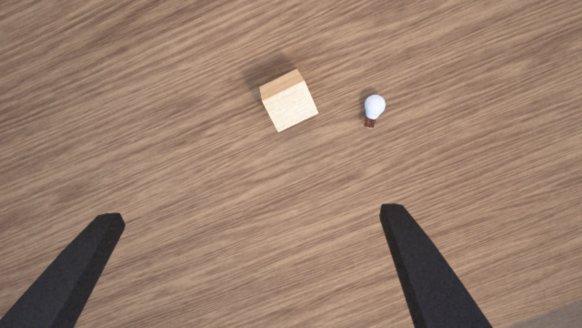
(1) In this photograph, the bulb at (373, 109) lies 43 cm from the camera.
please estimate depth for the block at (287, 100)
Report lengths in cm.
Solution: 37.6 cm
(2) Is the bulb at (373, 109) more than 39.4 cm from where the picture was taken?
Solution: yes
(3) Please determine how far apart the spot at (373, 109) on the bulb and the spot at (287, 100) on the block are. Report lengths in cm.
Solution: 12.6 cm
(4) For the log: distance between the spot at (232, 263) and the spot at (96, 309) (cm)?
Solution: 26 cm
